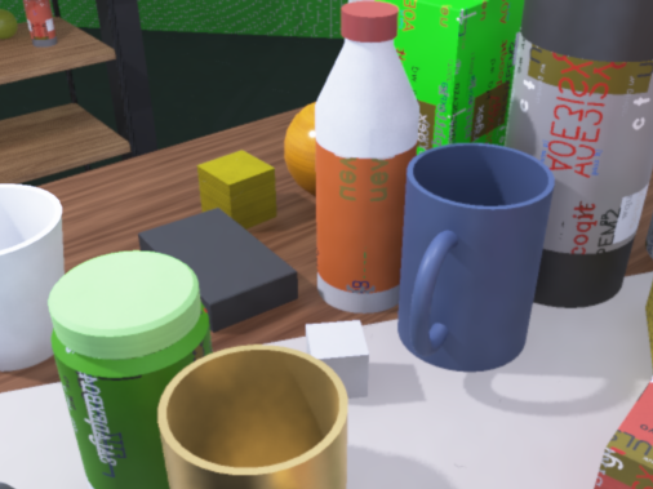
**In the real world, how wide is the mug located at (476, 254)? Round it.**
7 centimeters

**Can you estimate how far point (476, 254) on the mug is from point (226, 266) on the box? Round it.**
17 centimeters

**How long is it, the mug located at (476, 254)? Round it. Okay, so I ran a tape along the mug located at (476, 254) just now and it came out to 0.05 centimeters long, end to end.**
I think there's been a mix-up: it looks like 13 centimeters, not 0.05 centimeters.

